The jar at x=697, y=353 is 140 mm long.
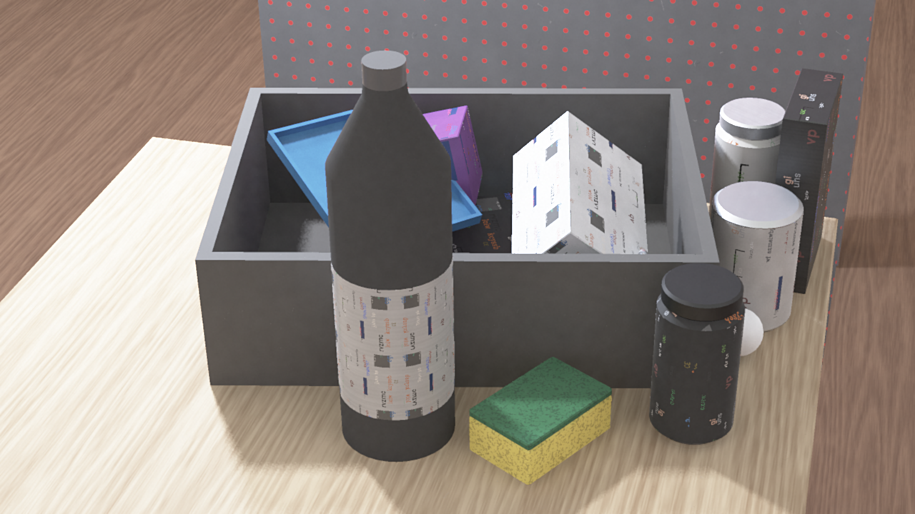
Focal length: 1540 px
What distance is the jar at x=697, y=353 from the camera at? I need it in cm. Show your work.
Real size ~ 14.0 cm (your figure)
Edges: (686, 443), (705, 263)
Apparent size = sqrt((705 - 686)**2 + (443 - 263)**2) = 181 px
Depth = focal length * real size / apparent size = 1540 * 14.0 / 181 = 119.1 cm
